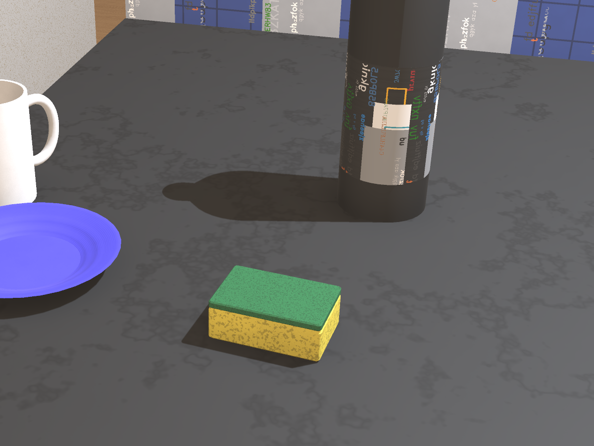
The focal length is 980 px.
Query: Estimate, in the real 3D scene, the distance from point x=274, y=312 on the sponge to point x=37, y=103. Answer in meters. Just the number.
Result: 0.359
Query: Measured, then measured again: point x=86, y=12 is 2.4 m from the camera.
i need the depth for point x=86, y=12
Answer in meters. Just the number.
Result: 2.4
